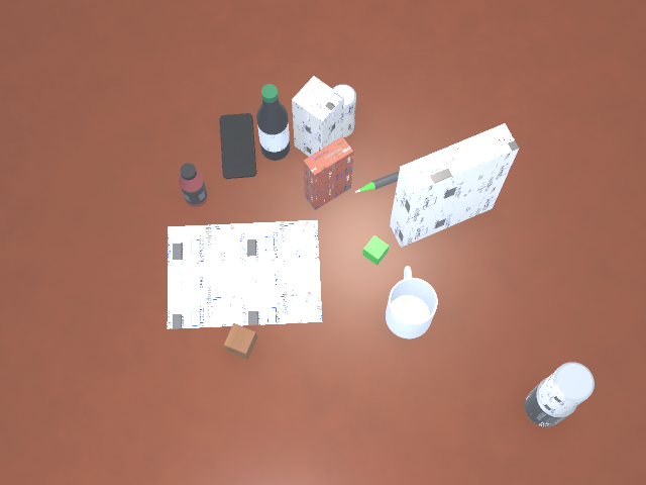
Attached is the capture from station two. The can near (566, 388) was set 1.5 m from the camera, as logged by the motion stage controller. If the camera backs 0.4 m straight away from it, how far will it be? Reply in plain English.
That would be 1.9 m.
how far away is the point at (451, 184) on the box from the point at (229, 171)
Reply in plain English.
In the real scene, the point at (451, 184) on the box and the point at (229, 171) are separated by 0.48 m, point to point.
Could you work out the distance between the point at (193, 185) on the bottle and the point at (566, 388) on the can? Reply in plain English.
The straight-line distance between the point at (193, 185) on the bottle and the point at (566, 388) on the can is 0.77 m.
